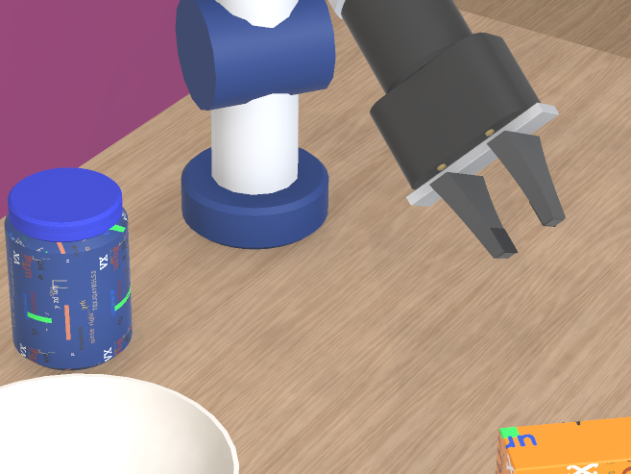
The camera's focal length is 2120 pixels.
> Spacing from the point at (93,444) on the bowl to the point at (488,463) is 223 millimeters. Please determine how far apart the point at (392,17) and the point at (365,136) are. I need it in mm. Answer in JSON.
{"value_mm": 478}
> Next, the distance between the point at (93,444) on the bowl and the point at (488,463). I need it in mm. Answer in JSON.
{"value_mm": 223}
